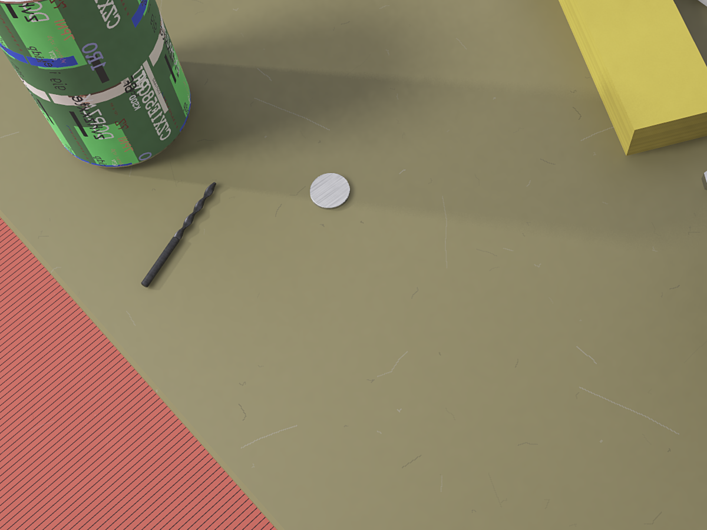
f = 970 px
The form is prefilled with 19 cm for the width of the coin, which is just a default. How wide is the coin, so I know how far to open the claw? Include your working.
Depth ≈ 43.9 cm
Edge pixels: (310, 191), (349, 191)
Span in pixels = 349 − 310 = 39 px
Real span = depth × span in pixels / focal length = 43.9 × 39 / 970 = 1.8 cm
